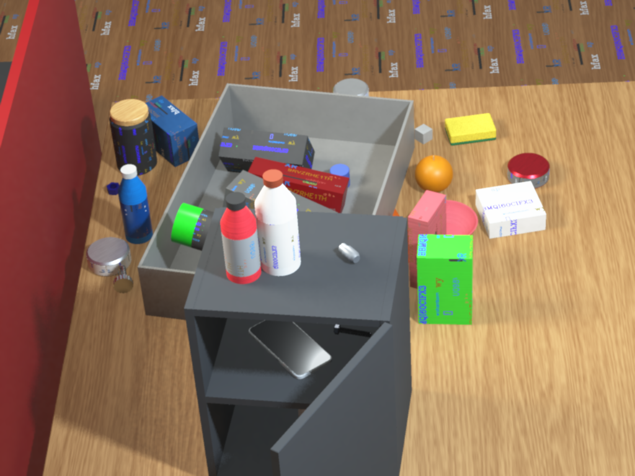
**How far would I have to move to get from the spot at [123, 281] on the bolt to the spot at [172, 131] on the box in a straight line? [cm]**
Approx. 41cm.

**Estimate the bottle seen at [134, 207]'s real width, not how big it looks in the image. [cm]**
Approx. 5cm.

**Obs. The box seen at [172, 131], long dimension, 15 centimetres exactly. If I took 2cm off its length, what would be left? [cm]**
13cm.

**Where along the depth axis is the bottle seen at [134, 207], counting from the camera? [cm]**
Approx. 336cm.

